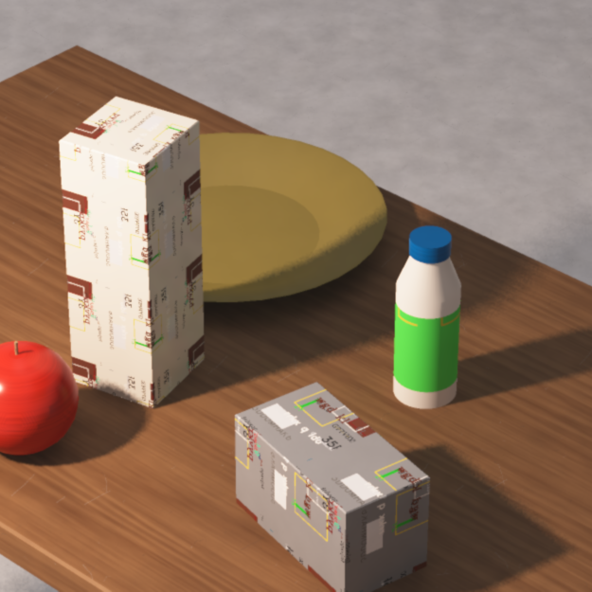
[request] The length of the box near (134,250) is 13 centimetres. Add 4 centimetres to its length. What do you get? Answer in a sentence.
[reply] That comes to 17 centimetres.
